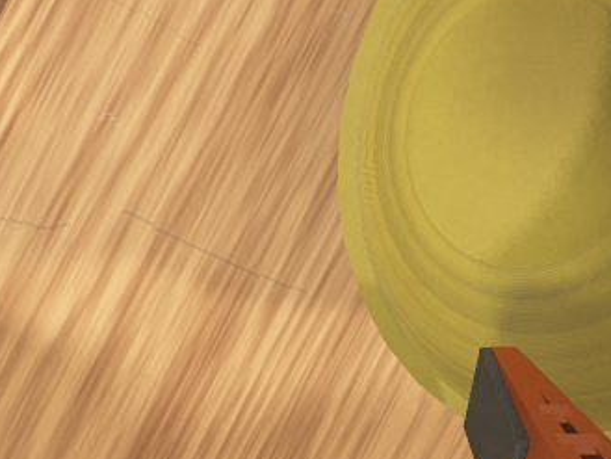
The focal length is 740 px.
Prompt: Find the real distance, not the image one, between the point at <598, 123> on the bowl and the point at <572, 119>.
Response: Around 0.007 m.

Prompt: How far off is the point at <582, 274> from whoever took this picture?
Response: It's 0.169 m away.

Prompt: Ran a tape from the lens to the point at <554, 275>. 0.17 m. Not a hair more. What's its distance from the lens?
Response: Based on your figure, 0.17 m.

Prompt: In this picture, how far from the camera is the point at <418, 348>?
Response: The camera is 0.134 m from the point at <418, 348>.

